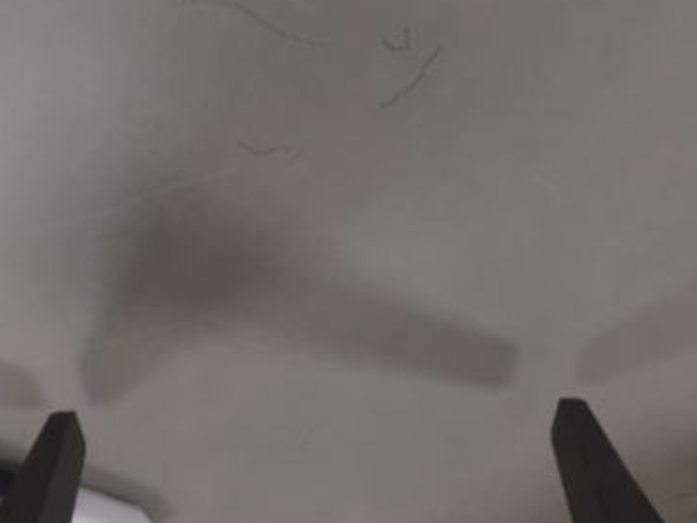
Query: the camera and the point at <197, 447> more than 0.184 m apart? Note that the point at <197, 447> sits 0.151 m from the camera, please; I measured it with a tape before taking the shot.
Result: no
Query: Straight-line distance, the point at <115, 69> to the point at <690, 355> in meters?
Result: 0.106
